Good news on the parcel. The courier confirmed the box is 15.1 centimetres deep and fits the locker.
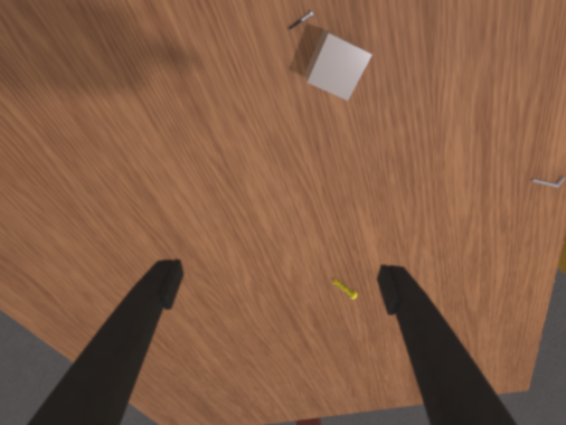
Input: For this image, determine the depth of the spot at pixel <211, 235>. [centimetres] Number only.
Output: 42
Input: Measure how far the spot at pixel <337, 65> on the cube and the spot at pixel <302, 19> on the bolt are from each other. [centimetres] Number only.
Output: 5.6
